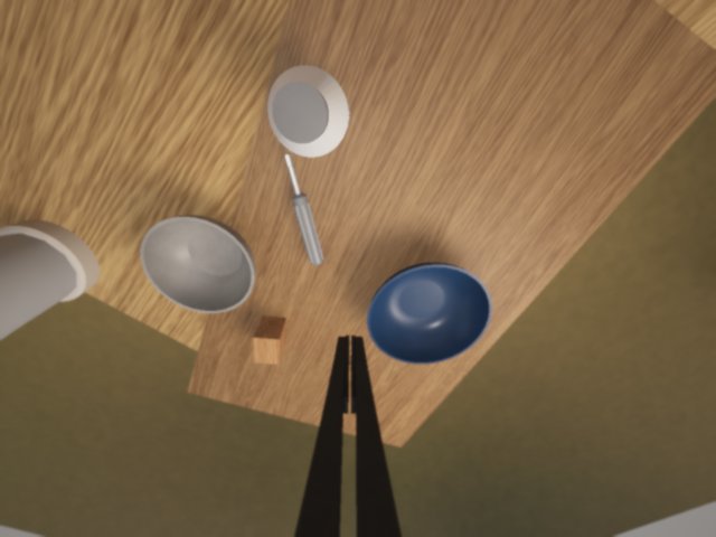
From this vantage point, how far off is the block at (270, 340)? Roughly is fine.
~32 cm.

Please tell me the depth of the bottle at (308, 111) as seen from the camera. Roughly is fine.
~15 cm.

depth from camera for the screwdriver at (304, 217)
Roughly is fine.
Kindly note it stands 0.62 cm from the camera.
About 28 cm, going by the photo. Is 0.62 cm a typo?

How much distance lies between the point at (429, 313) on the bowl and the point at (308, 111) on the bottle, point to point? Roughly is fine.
~27 cm.

